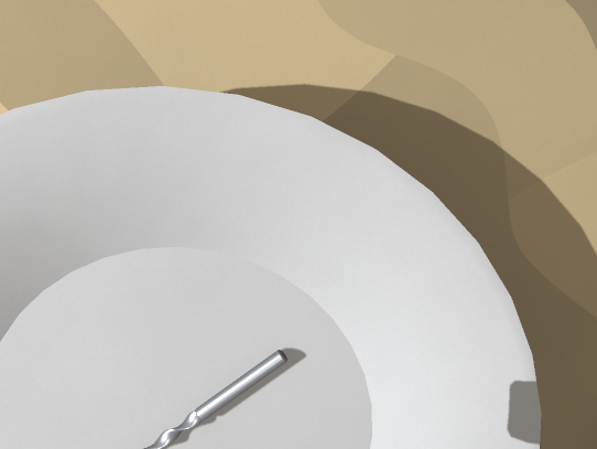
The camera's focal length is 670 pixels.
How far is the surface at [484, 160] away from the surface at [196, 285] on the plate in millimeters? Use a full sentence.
The straight-line distance between the surface at [196, 285] on the plate and the surface at [484, 160] is 76 mm.
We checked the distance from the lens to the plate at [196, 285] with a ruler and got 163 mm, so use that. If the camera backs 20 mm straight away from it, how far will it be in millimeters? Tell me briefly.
It works out to 183 mm.
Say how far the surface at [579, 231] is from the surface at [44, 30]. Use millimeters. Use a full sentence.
The 3D distance between the surface at [579, 231] and the surface at [44, 30] comes to 136 mm.
